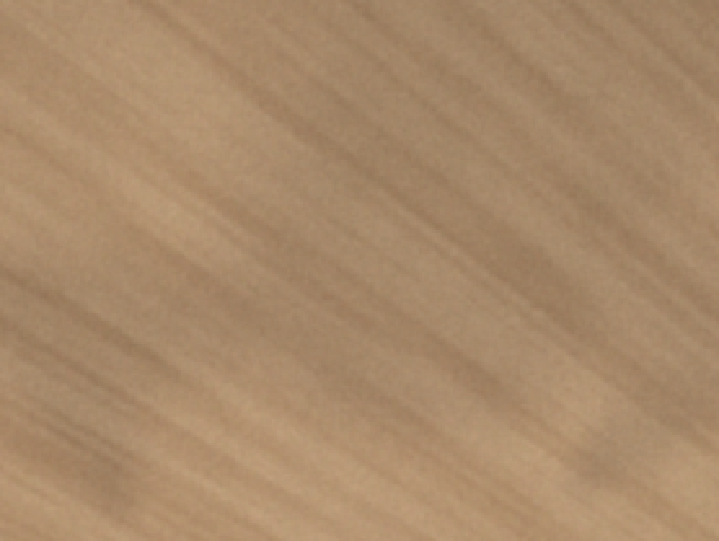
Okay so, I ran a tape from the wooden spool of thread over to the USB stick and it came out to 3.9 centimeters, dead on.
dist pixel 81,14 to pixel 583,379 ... 13 centimeters
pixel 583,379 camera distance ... 19.2 centimeters
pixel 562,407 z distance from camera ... 19.3 centimeters
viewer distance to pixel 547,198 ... 18 centimeters
